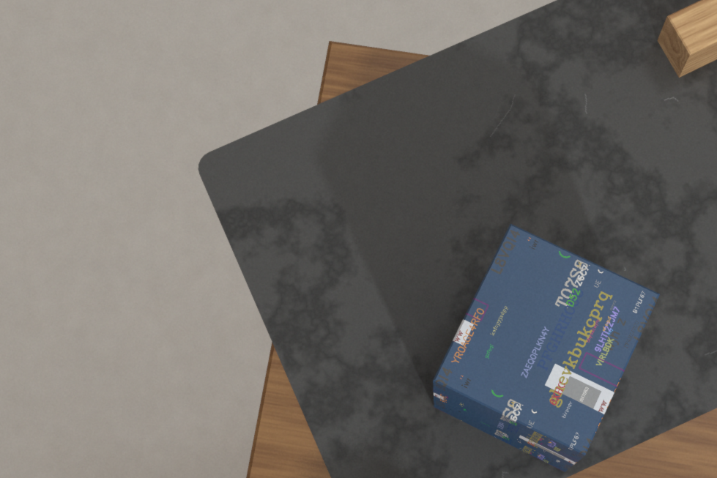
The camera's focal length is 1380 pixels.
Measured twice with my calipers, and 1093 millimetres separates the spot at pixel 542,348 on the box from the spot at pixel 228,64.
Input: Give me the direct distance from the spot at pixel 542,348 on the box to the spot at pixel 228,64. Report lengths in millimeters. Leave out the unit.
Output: 1093
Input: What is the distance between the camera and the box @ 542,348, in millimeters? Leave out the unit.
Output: 654
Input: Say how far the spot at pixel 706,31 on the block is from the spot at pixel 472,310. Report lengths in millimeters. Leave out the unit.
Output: 228
